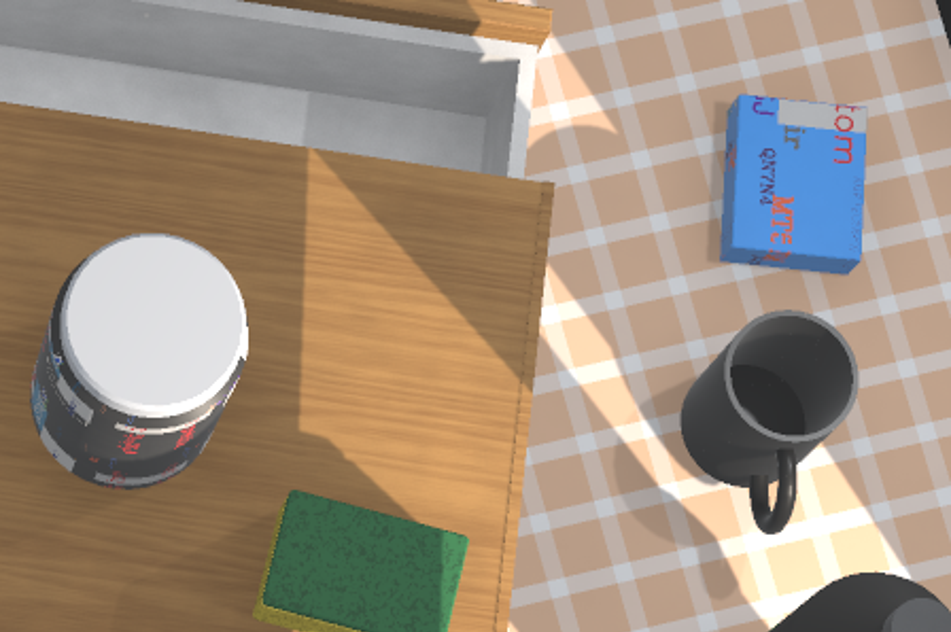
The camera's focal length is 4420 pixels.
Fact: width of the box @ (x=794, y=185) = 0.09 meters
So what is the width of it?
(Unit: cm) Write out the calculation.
Physical span ≈ 9.0 cm (given)
So the width is 9.0 cm.
